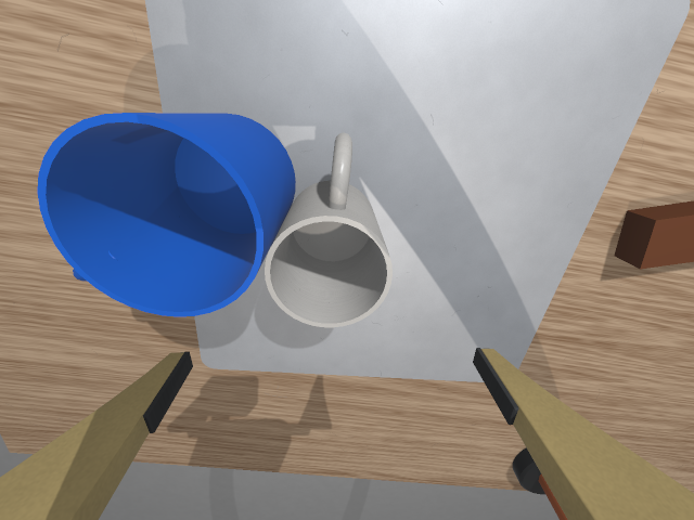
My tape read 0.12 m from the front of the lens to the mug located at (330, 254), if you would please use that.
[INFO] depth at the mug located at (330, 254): 0.12 m
